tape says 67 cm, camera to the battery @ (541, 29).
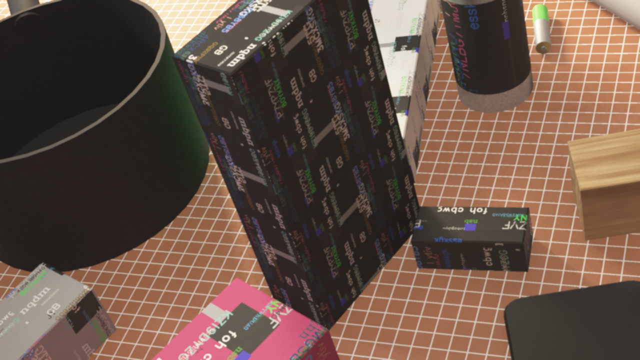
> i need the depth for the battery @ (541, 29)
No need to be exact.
I'll go with the given 67 cm.
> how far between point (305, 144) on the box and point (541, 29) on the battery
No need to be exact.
Straight line: 26 cm.
